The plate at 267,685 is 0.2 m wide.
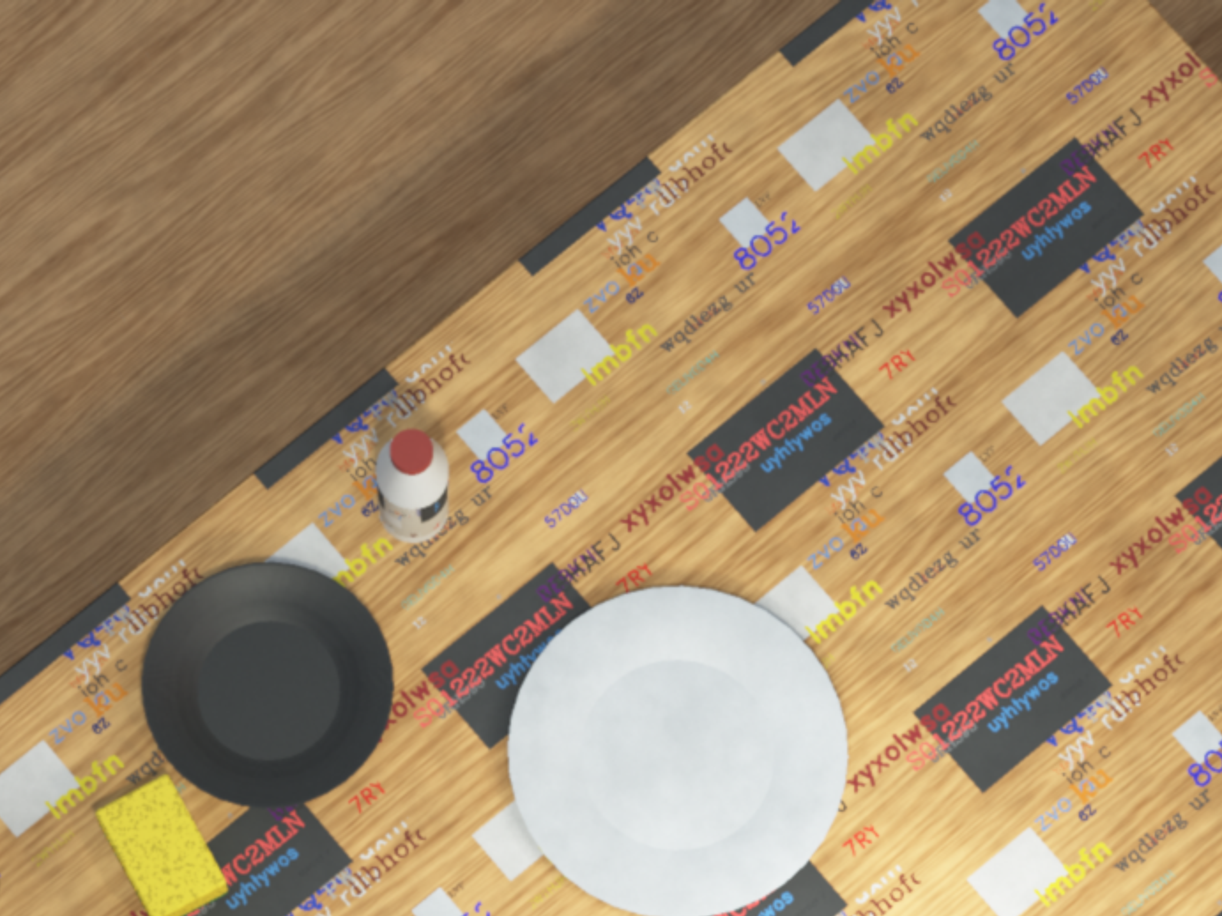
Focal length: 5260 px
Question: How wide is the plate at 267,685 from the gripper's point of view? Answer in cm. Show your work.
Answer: True size ≈ 20.0 cm (from the question)
There's nothing to calculate: the width is 20.0 cm.
